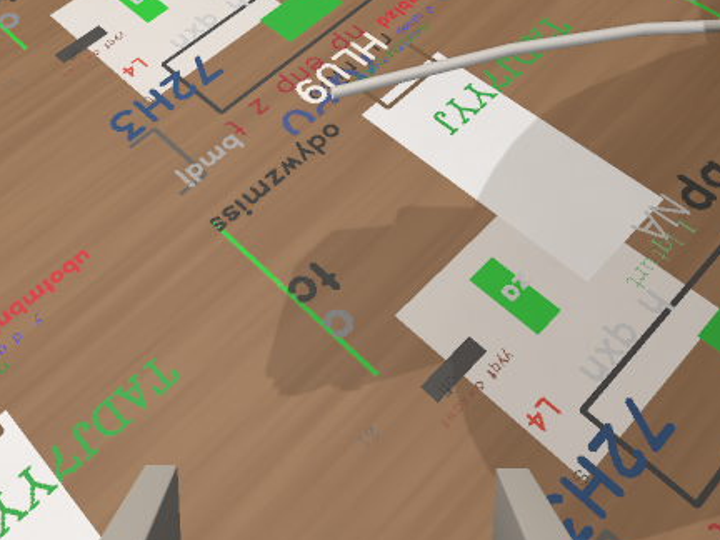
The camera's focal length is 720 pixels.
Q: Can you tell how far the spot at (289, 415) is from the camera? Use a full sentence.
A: The distance from the camera to the spot at (289, 415) is 16.6 cm.
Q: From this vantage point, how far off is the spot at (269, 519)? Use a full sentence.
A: The distance from the camera to the spot at (269, 519) is 15.6 cm.
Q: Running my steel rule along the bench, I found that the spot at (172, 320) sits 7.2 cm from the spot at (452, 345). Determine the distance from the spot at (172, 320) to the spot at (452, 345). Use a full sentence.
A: Going straight from the spot at (172, 320) to the spot at (452, 345) covers 7.2 cm.
